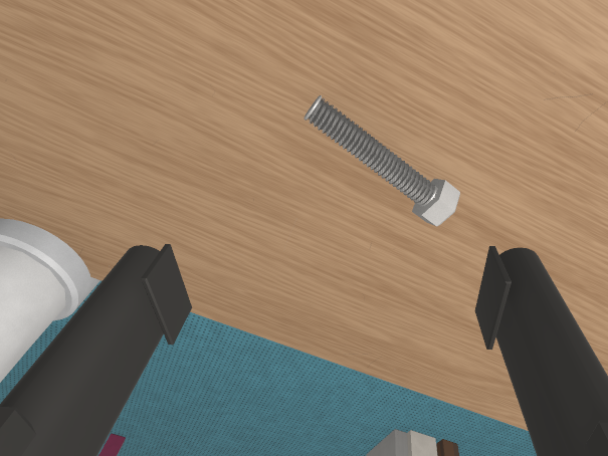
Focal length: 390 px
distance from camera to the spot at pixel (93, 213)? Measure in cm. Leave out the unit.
29.7

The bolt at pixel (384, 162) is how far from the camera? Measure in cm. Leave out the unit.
21.7

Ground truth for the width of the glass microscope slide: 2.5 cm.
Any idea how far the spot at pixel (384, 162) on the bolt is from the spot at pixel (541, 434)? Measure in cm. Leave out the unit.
16.6

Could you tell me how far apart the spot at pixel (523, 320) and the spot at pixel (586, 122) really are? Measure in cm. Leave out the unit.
18.2

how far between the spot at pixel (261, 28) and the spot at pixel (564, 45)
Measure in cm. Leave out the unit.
15.3

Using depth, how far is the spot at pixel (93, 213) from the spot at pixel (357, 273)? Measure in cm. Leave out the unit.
19.2

